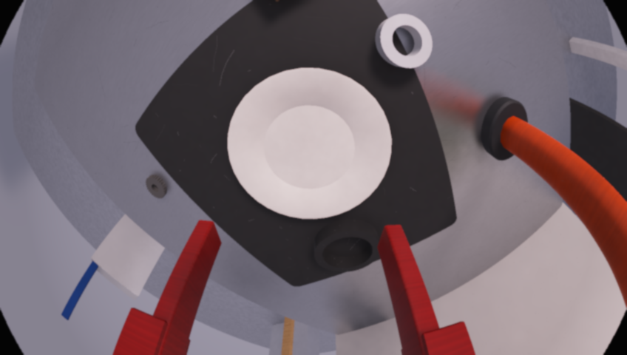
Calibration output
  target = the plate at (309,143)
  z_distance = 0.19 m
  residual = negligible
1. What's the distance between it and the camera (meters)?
The plate at (309,143) is at a depth of 0.19 m.
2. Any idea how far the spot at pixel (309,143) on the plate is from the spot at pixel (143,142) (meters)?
Going straight from the spot at pixel (309,143) on the plate to the spot at pixel (143,142) covers 0.2 m.
